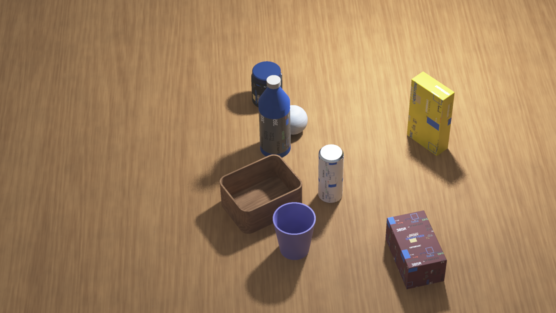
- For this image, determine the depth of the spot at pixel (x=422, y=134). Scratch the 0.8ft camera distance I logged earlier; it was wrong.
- approx. 8.8ft
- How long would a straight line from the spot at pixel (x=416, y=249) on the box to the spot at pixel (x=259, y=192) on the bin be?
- approx. 1.3ft
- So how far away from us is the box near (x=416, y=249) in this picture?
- approx. 7.9ft
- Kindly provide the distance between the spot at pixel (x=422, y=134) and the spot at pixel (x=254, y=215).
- approx. 1.5ft
